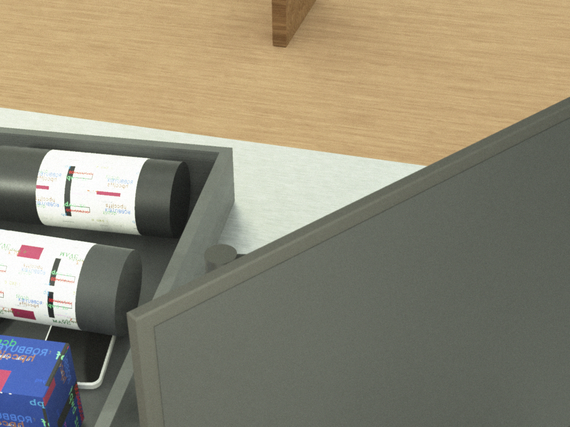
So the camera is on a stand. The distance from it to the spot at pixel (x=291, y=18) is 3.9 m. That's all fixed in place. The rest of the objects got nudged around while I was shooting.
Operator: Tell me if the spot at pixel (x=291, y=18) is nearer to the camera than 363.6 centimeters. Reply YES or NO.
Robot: NO
